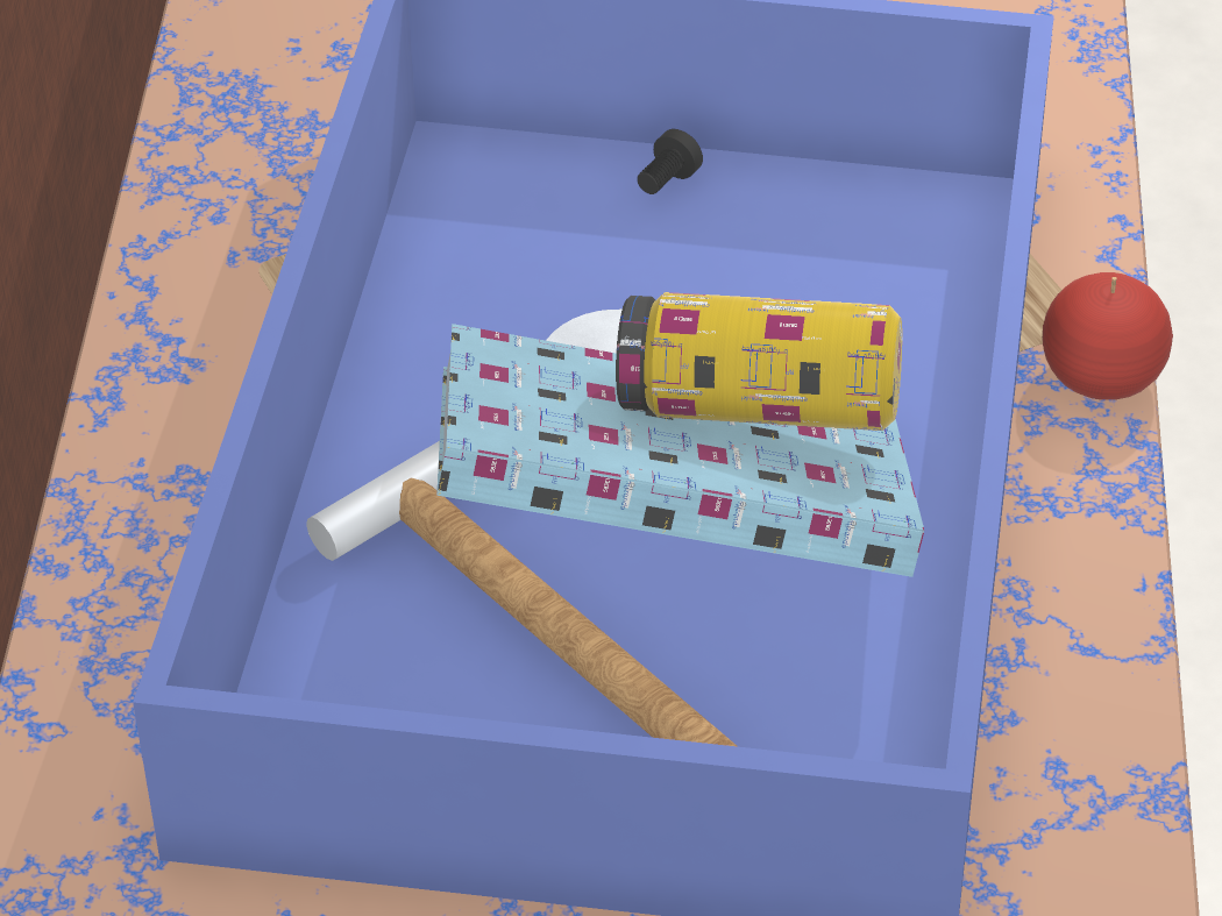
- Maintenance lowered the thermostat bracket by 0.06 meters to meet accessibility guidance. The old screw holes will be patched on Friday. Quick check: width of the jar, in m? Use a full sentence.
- For the jar, the width is 0.07 meters.
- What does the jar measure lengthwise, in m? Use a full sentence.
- Along its longest axis, the jar measures 0.15 meters.
